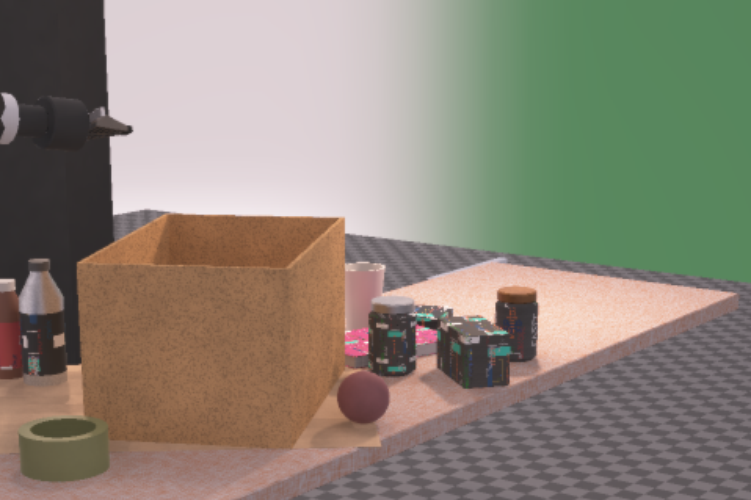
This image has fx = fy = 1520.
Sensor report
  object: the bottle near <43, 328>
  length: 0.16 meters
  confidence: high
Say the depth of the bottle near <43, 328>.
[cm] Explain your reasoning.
Actual size: about 16.0 cm, as given
Opposite edges: (38, 259), (45, 384)
Size in the image = sqrt((45 - 38)^2 + (384 - 259)^2) = 125 px
Distance = focal length * actual size / size in the image = 1520 * 16.0 / 125 = 194.6 cm
